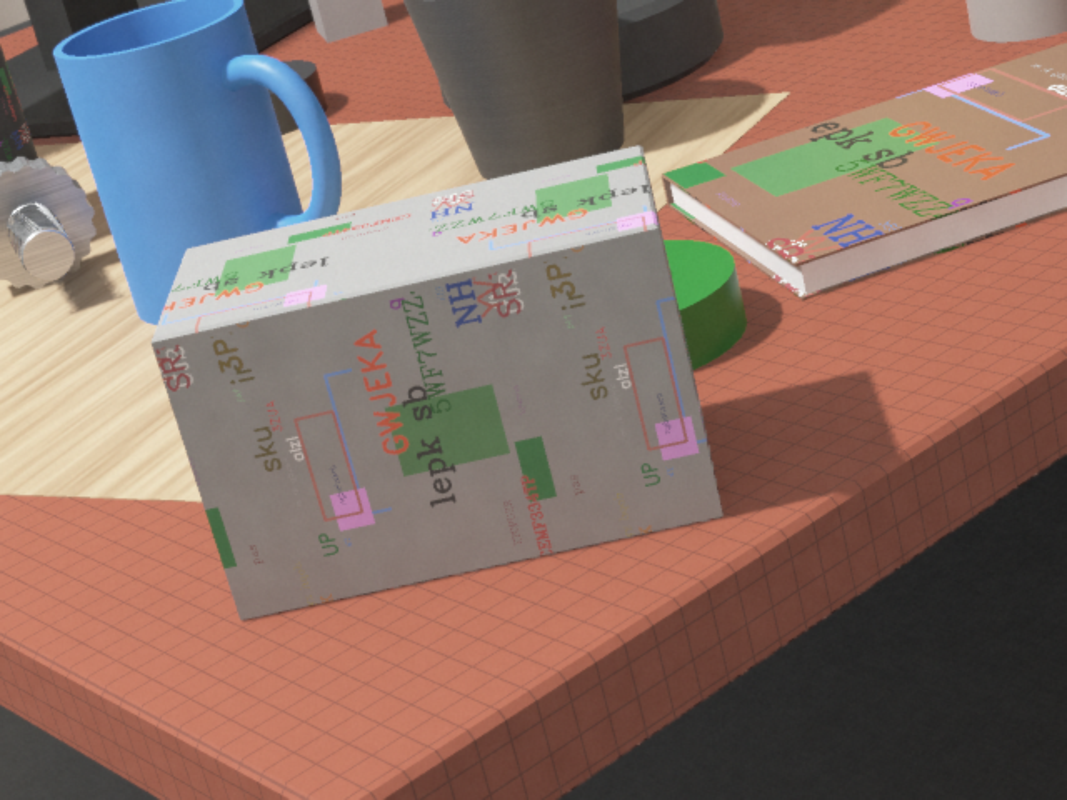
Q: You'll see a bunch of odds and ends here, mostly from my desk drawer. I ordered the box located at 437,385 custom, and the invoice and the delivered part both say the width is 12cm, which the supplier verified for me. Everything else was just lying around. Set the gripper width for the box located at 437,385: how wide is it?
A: 12cm
